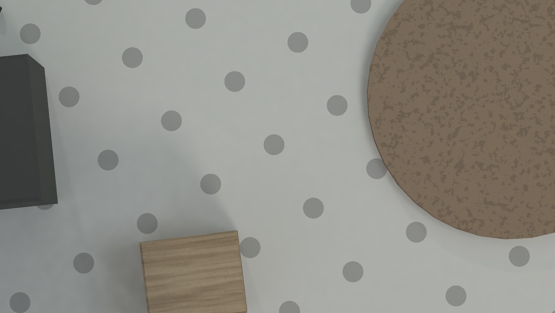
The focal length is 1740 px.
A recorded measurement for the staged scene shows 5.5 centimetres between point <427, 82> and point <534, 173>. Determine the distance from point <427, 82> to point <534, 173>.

5.5 centimetres

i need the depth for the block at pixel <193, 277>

approximately 64.4 centimetres

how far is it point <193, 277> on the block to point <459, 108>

approximately 12.7 centimetres

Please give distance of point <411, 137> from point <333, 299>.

approximately 7 centimetres

